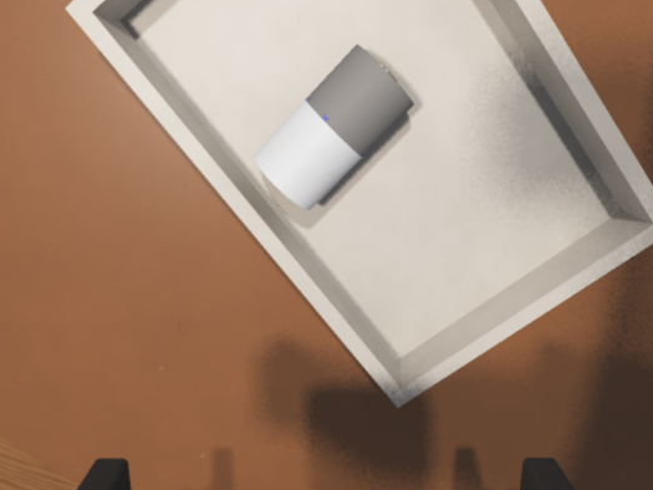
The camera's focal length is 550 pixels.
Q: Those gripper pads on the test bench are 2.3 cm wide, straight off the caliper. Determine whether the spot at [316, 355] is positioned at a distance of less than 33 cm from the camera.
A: yes
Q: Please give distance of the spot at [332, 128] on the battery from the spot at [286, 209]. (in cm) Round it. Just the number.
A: 6
